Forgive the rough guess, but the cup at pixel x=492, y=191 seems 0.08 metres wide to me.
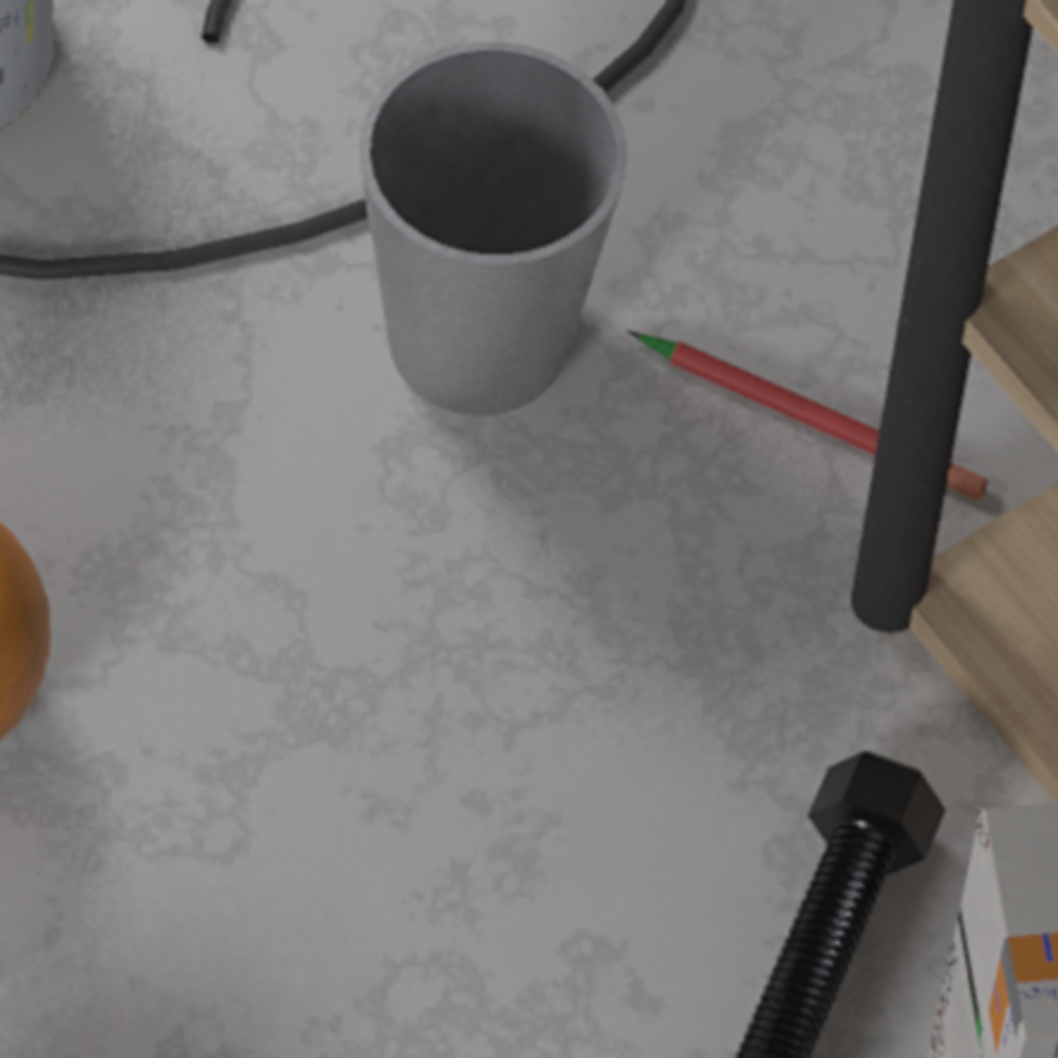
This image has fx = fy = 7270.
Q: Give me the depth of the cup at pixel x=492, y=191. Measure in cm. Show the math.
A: Actual size: about 6.8 cm
Endpoints: (370, 227), (608, 227)
Size in the image = 608 - 370 = 238 px
Depth = focal length * actual size / size in the image = 7270 * 6.8 / 238 = 207.7 cm
